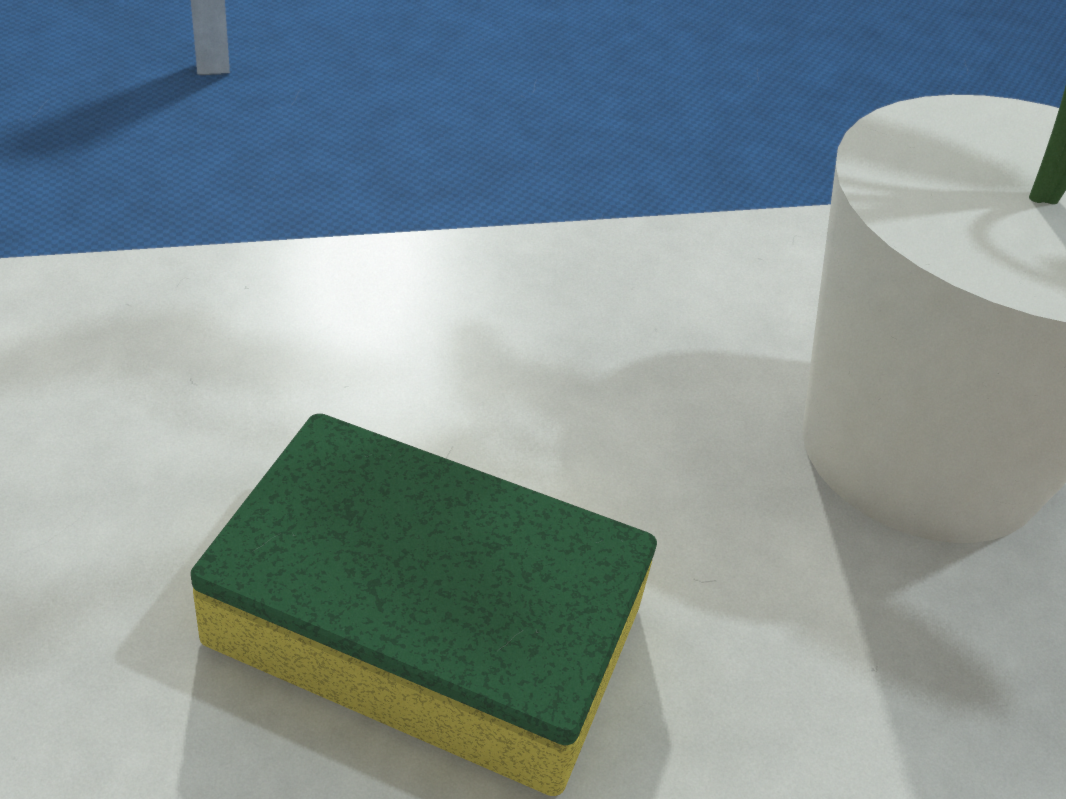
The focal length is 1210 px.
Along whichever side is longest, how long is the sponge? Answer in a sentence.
That's around 107 mm.

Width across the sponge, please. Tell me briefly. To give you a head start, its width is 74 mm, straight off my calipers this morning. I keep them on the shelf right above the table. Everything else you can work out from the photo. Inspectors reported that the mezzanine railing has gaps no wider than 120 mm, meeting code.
Based on your figure, 74 mm.

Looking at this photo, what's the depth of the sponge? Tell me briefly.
Depth: 310 mm.

